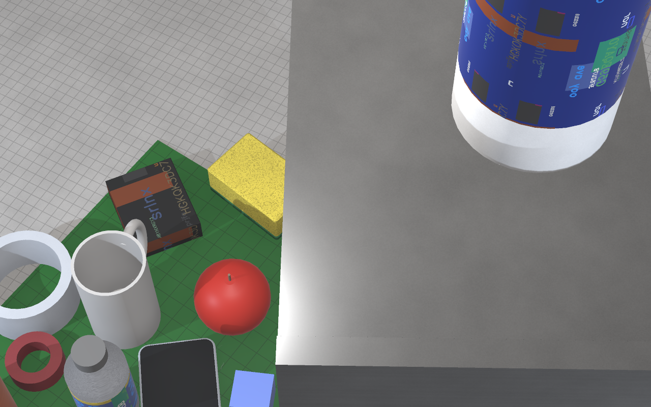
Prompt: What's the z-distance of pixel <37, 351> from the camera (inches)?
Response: 45.5 in

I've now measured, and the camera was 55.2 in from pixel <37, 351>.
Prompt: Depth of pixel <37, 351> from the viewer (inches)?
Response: 55.2 in

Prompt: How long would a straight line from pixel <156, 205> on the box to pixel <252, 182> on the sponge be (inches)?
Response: 4.8 in

